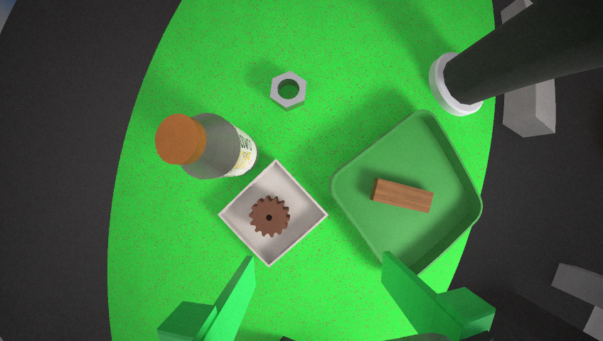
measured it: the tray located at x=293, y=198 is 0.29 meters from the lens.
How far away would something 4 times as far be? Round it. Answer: 1.16 meters
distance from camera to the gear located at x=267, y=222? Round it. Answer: 0.27 meters
